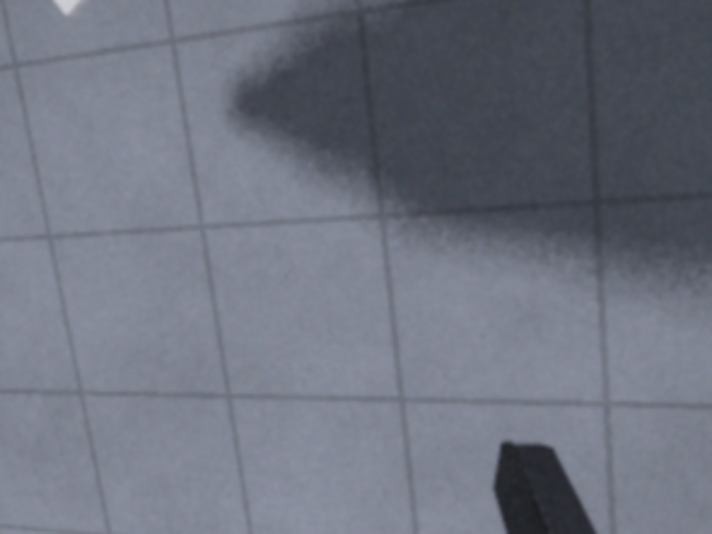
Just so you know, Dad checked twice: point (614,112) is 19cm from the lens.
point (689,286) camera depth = 19.8cm
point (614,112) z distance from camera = 19cm
